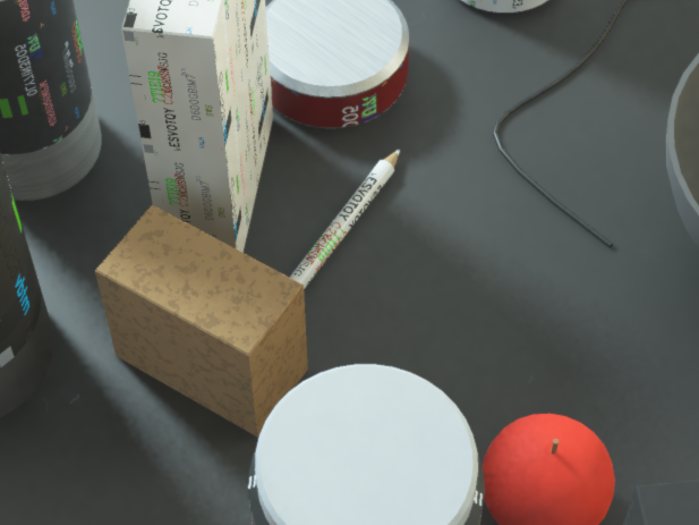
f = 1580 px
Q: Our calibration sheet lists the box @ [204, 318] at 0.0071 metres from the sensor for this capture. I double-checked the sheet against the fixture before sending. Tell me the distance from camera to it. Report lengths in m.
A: It looks closer to 0.708 metres, so I'd double-check that 0.0071 metres.
